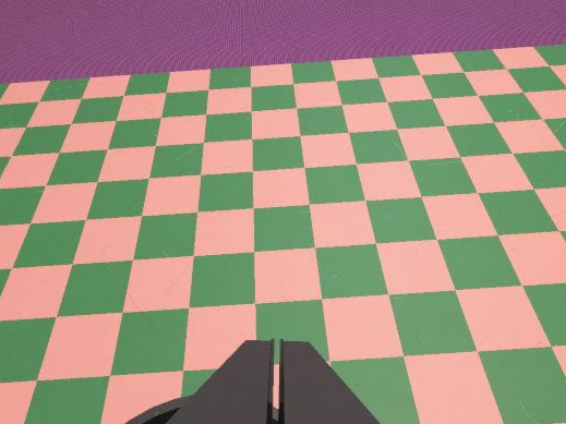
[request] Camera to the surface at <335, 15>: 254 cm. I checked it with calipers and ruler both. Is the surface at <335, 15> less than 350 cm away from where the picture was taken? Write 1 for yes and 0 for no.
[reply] 1
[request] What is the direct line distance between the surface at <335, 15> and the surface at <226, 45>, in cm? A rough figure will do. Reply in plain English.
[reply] The distance from the surface at <335, 15> to the surface at <226, 45> is 59 cm.
